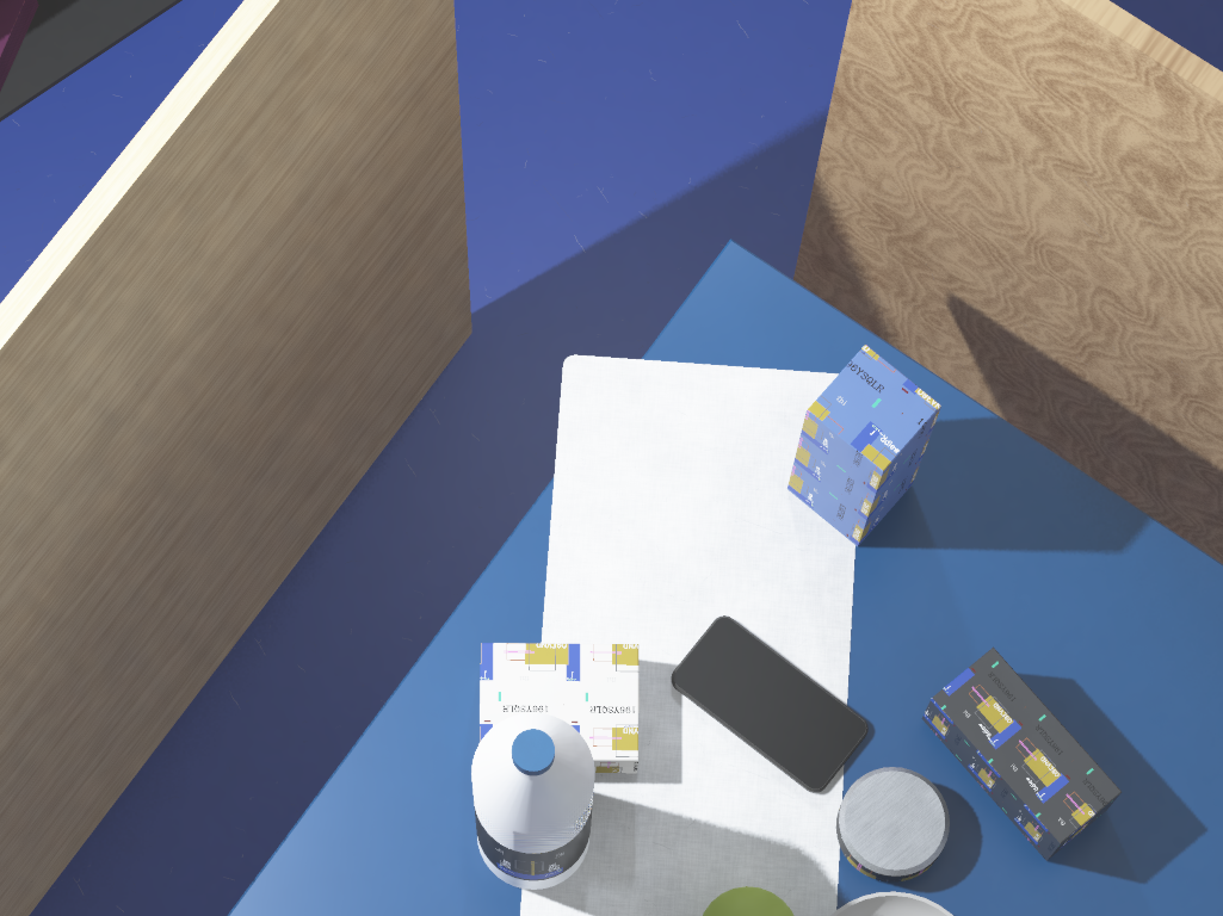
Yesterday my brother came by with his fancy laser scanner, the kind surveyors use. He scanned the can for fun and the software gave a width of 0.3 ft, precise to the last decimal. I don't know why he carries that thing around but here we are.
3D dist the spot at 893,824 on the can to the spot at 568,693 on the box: 1 ft.
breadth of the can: 0.3 ft.
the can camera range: 9.5 ft.
